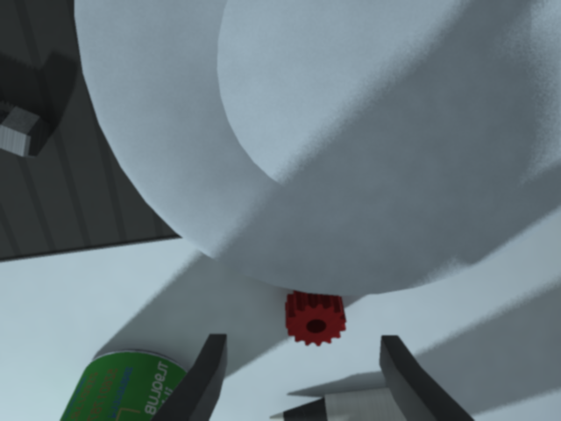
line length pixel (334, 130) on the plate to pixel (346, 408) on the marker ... 7 in
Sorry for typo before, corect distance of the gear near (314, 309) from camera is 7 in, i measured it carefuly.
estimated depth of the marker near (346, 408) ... 9 in
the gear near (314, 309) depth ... 7 in
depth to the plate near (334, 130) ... 6 in
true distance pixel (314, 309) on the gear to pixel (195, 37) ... 5 in
